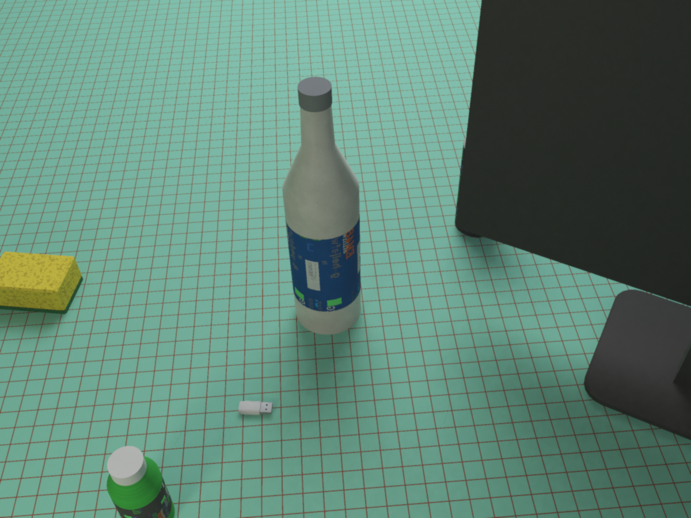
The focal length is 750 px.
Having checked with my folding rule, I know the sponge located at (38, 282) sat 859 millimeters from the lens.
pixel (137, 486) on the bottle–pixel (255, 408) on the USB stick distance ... 166 millimeters.
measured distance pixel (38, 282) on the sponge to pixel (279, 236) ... 290 millimeters.
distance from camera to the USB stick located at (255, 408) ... 774 millimeters.
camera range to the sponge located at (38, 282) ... 859 millimeters.
